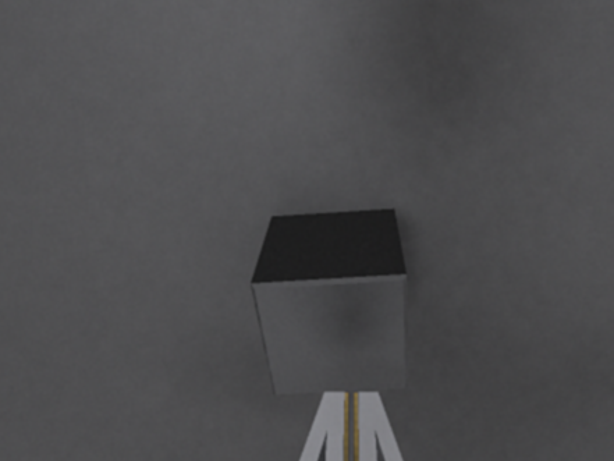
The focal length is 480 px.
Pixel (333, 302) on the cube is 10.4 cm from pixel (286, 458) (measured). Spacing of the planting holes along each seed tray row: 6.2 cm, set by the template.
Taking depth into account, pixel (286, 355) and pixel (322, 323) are 1.3 cm apart.
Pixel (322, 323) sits 10.5 cm from the camera.
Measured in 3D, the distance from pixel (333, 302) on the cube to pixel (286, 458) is 10.4 cm.
